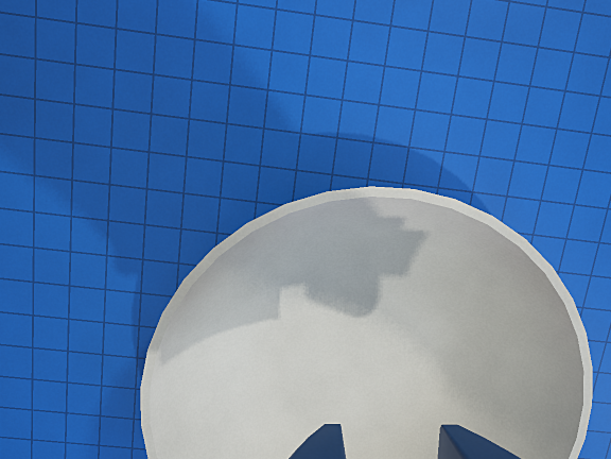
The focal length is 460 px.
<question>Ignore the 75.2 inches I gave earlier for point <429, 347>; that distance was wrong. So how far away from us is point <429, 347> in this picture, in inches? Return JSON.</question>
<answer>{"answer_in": 7.2}</answer>
